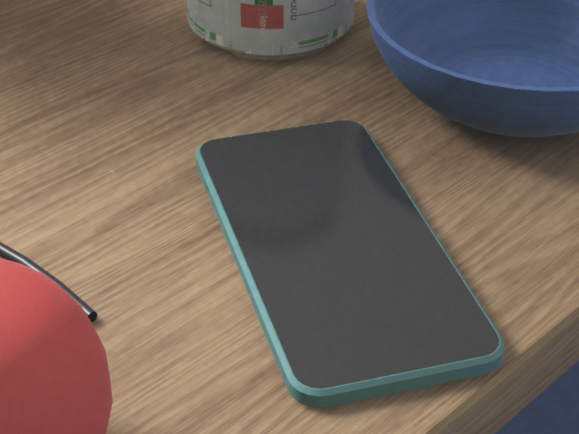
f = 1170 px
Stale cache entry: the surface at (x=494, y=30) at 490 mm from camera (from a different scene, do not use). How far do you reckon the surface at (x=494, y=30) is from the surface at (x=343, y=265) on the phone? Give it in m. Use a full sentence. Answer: In the real scene, the surface at (x=343, y=265) on the phone and the surface at (x=494, y=30) are separated by 0.195 metres, point to point.
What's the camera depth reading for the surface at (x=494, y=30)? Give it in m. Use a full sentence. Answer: In camera coordinates, the surface at (x=494, y=30) has a depth of 0.565 metres.
